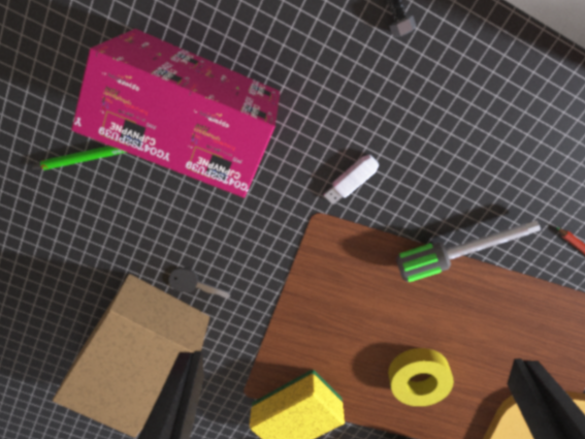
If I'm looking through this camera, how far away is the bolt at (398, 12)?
36.4 cm
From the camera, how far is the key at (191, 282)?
48.5 cm
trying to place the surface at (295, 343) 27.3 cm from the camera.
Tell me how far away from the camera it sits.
52.2 cm
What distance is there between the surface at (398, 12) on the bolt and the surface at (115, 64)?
20.2 cm
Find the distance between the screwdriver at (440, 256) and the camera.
44.2 cm
